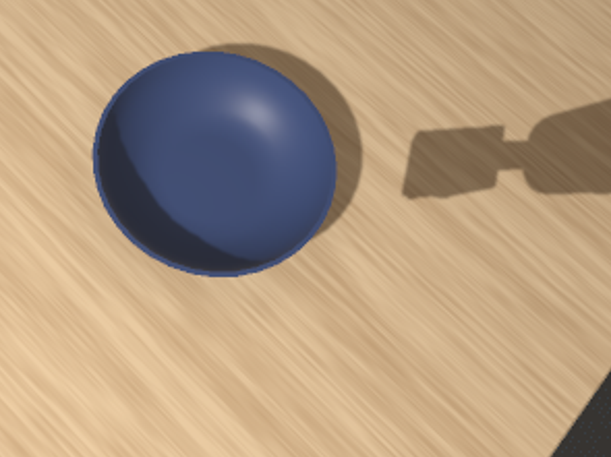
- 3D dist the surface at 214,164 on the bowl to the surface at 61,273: 0.12 metres
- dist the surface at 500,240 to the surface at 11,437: 0.32 metres
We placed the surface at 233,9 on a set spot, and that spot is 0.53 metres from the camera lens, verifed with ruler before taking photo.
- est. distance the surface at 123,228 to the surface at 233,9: 0.19 metres
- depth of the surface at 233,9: 0.53 metres
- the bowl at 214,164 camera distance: 0.49 metres
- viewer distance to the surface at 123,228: 0.42 metres
